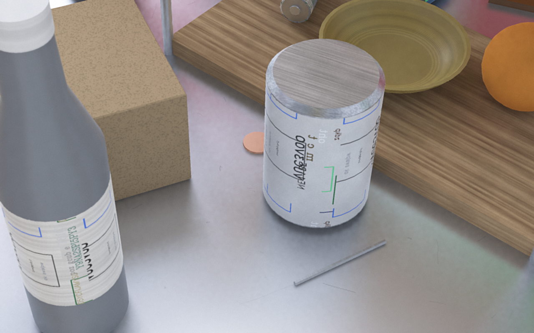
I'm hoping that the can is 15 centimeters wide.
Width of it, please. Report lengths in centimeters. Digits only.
7.1
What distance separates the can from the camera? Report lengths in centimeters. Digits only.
54.1
